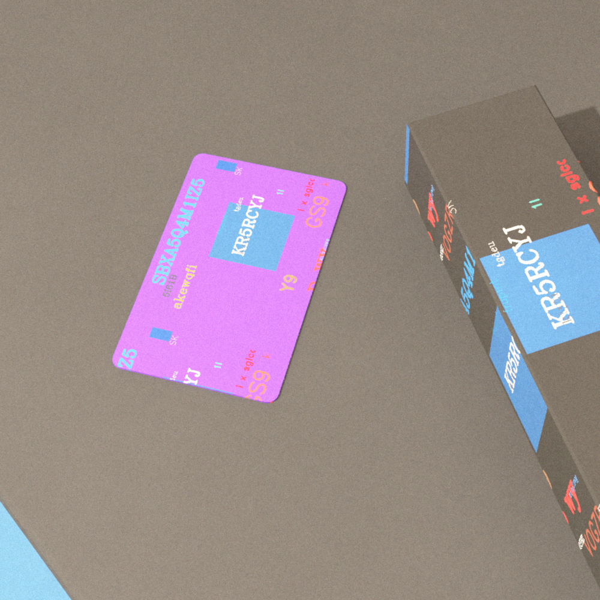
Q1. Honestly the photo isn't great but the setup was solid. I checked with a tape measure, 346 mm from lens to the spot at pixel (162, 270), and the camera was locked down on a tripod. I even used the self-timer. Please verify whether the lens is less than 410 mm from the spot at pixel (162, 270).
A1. Yes.

